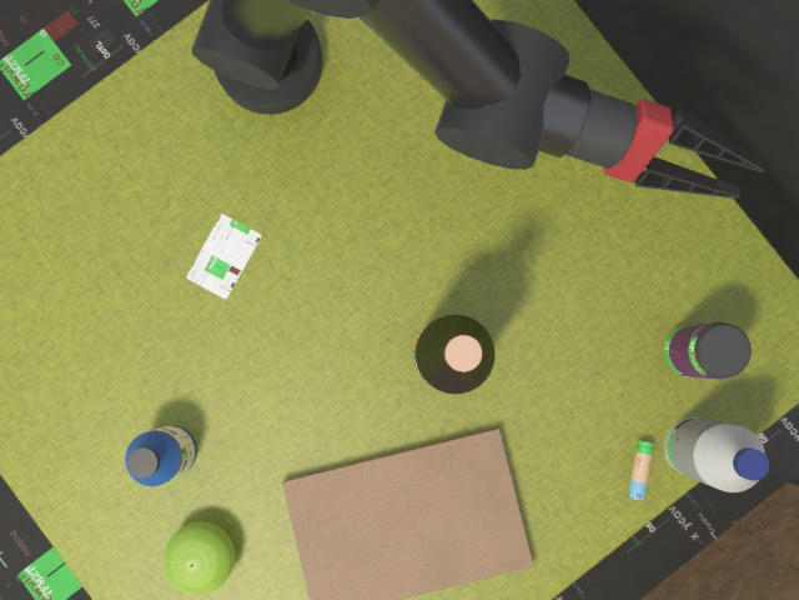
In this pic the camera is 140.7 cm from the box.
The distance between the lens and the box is 140.7 cm.
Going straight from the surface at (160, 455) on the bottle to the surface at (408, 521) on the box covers 39.4 cm.
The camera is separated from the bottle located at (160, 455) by 129.8 cm.
